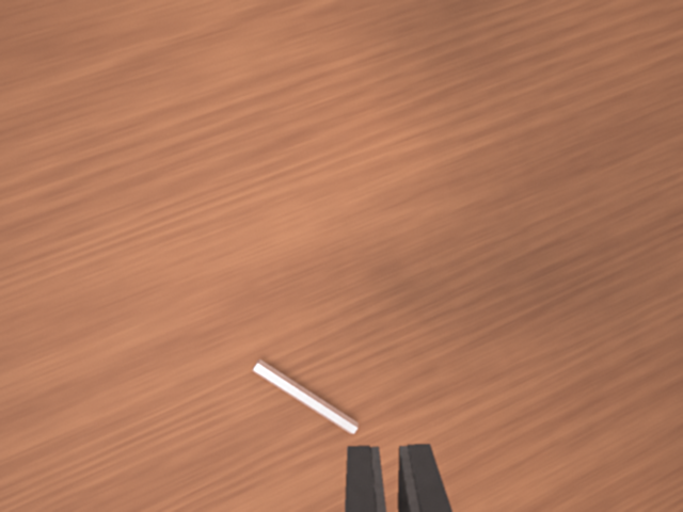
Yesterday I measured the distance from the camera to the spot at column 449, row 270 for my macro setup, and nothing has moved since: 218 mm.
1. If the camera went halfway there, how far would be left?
109 mm
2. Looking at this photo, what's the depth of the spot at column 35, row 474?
186 mm
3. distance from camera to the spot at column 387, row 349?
214 mm
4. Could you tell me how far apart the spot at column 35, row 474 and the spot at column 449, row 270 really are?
204 mm
